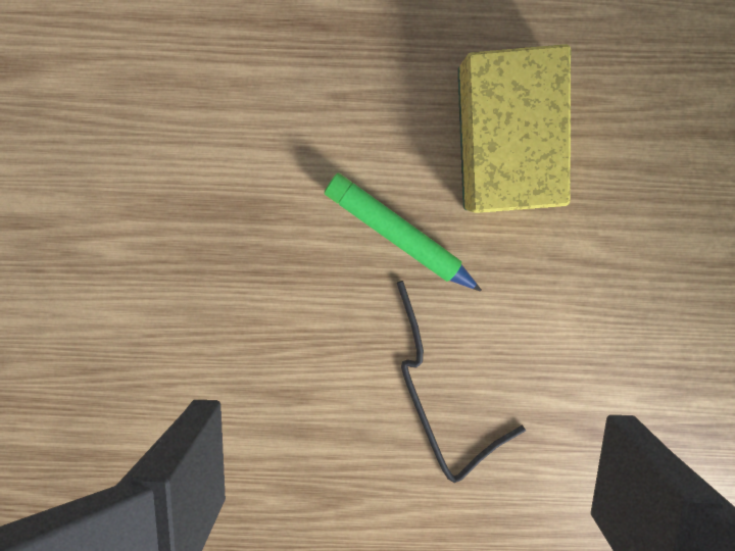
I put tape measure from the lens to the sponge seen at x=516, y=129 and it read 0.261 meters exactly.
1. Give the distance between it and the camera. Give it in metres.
0.261 meters.
